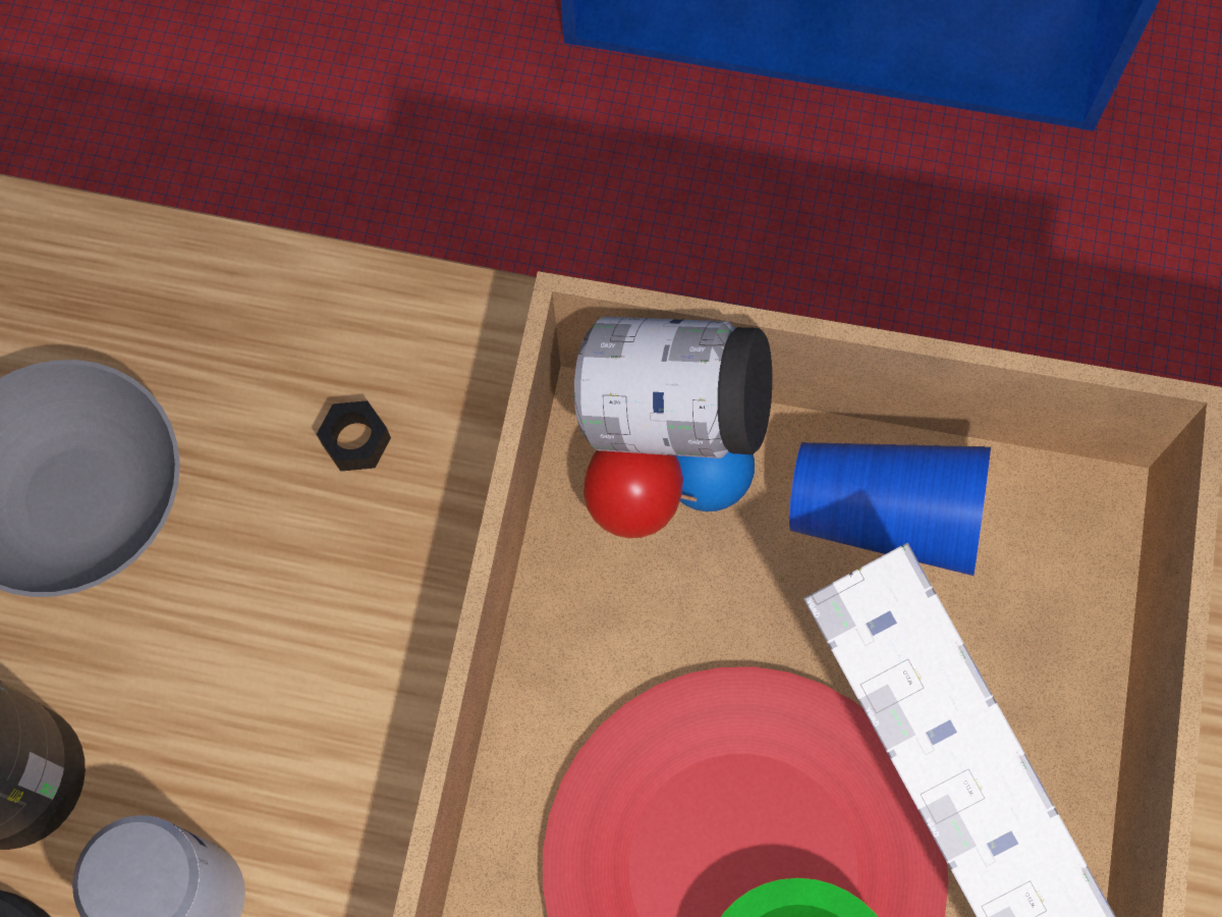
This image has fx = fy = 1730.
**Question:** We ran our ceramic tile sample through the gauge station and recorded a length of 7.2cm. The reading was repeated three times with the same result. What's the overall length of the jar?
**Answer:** close to 11.2cm

